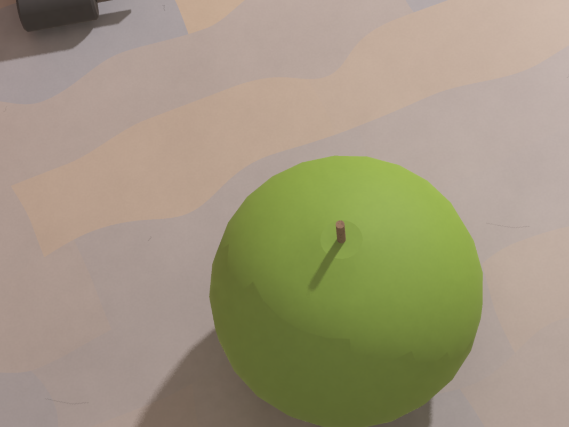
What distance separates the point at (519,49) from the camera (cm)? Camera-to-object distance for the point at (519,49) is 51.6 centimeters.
51.6 centimeters
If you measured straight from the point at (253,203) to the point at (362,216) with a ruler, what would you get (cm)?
approx. 3.6 centimeters
